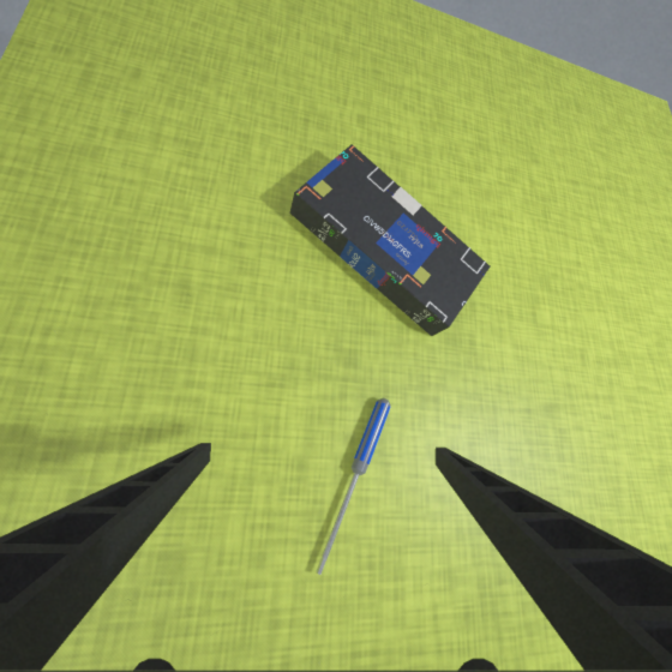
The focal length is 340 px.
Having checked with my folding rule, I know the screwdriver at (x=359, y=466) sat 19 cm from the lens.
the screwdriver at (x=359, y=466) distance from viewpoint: 19 cm
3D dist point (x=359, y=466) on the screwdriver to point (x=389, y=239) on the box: 14 cm
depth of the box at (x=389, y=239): 22 cm
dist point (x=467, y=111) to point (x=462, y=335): 22 cm
